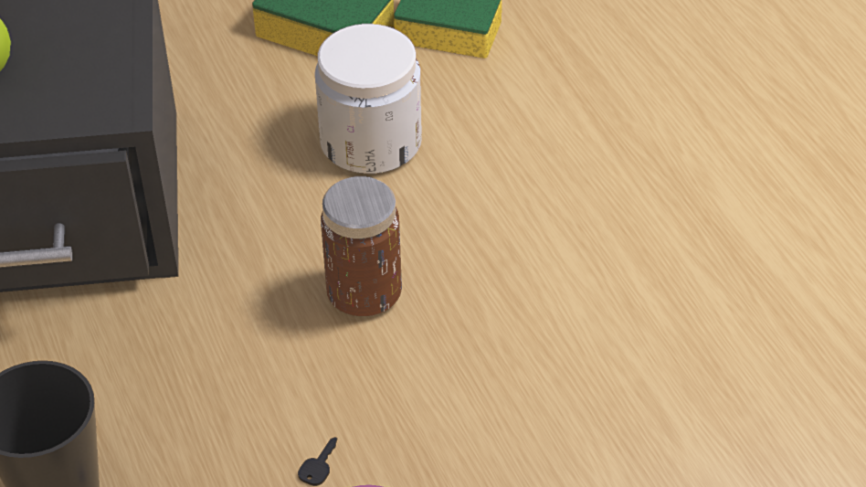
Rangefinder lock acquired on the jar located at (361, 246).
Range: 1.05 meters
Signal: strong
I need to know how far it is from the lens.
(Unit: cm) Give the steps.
Depth ≈ 105.0 cm (given)
Answer: 105.0 cm
